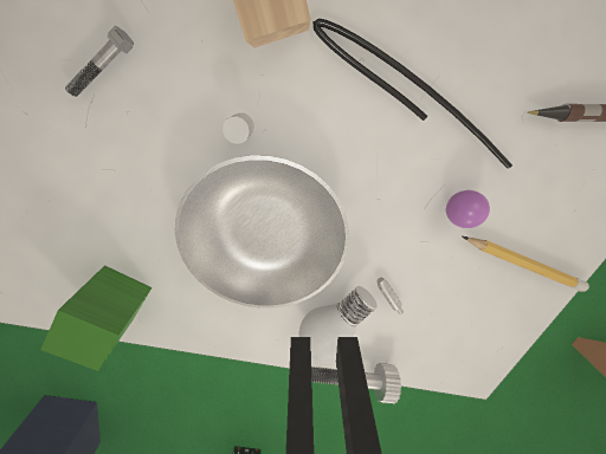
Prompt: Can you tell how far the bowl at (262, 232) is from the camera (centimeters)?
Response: 25.3 centimeters

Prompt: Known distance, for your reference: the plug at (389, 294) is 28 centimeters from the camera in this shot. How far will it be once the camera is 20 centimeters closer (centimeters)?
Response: 8 centimeters

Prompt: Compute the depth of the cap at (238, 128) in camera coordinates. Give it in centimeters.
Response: 19.6 centimeters

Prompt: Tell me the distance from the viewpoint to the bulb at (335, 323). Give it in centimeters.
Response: 25.8 centimeters

